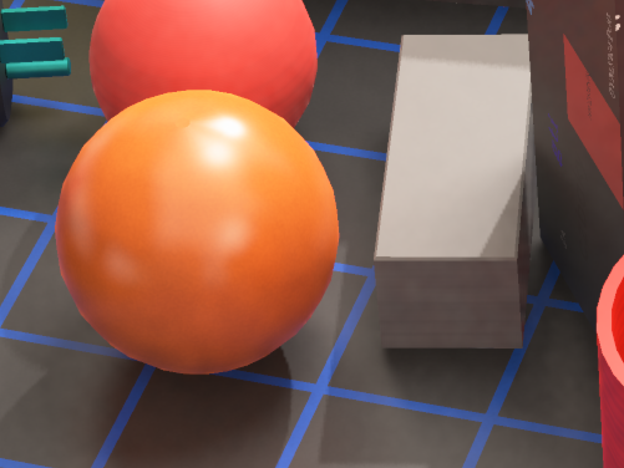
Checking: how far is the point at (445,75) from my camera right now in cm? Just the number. 103.8
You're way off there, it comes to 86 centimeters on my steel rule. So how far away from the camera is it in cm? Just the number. 86
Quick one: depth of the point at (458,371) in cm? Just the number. 82.9
